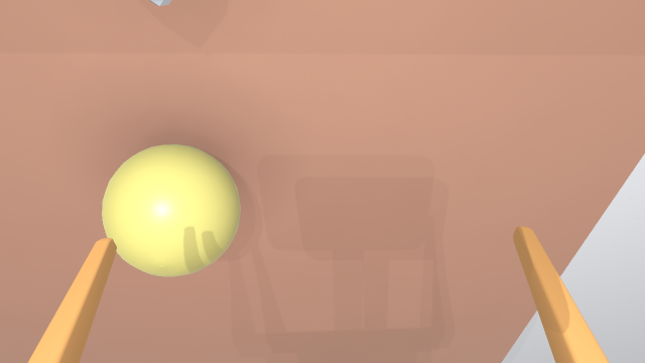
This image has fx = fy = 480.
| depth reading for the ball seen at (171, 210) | 7 inches |
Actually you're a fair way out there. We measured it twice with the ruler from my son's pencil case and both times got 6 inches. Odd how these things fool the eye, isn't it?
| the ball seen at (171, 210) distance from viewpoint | 6 inches |
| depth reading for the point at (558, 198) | 9 inches |
